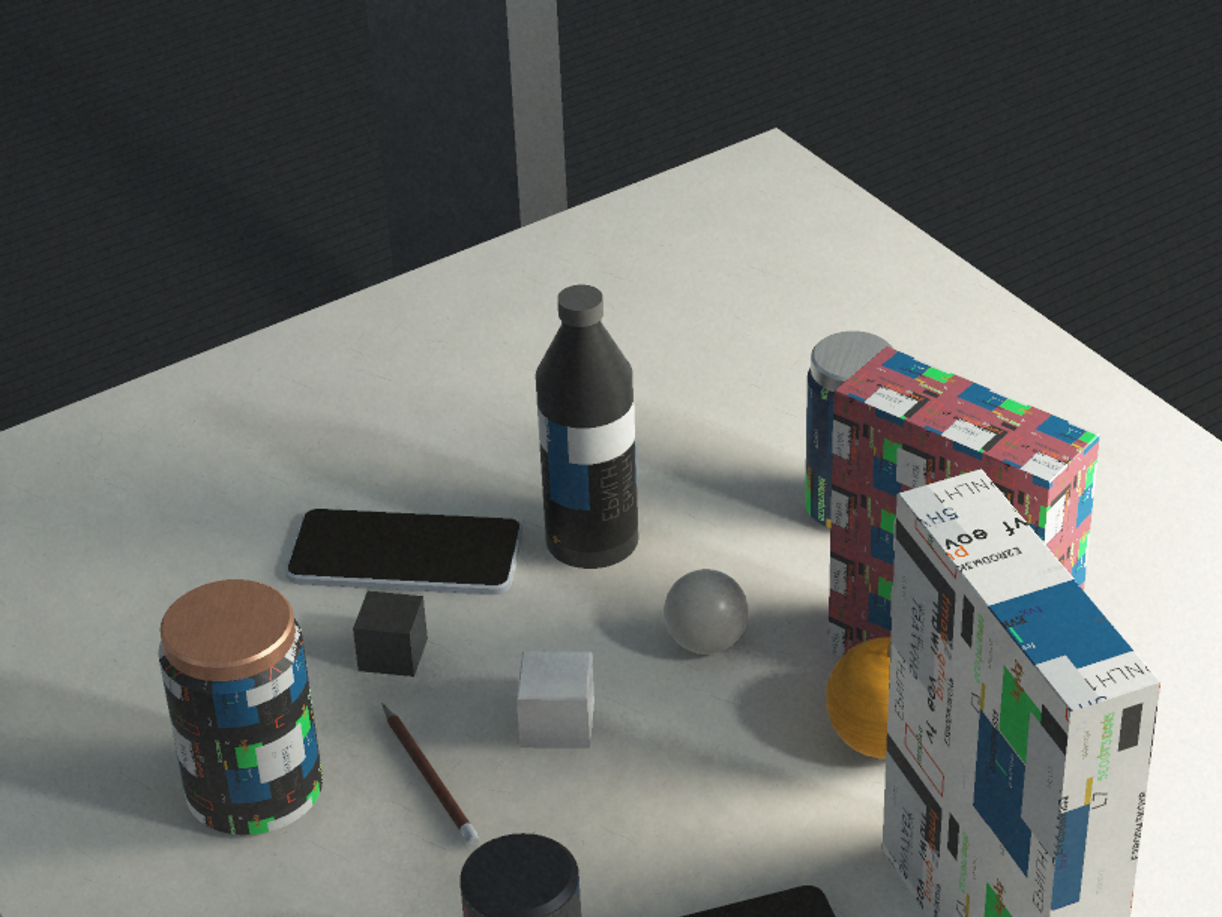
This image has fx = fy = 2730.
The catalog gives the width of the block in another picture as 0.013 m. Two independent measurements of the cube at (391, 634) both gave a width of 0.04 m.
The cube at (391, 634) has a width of 0.04 m.
